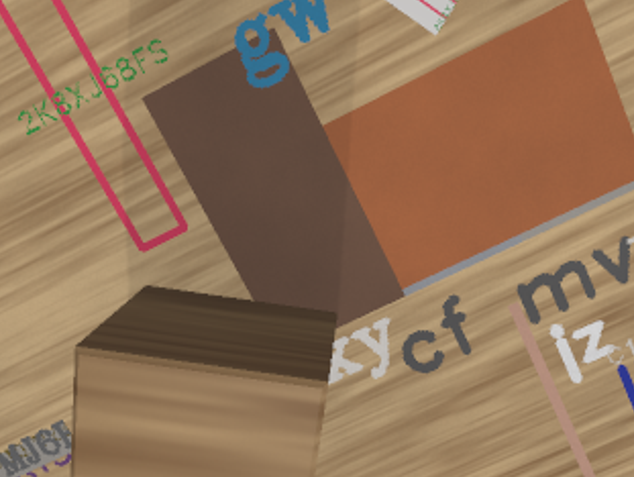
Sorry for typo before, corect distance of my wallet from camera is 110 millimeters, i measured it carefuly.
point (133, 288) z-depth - 204 millimeters.
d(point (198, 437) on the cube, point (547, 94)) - 121 millimeters.
